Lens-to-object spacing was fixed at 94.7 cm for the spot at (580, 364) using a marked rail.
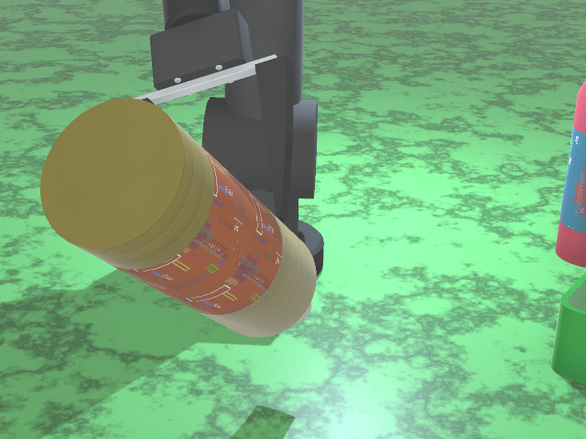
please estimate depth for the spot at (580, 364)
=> 94.7 cm
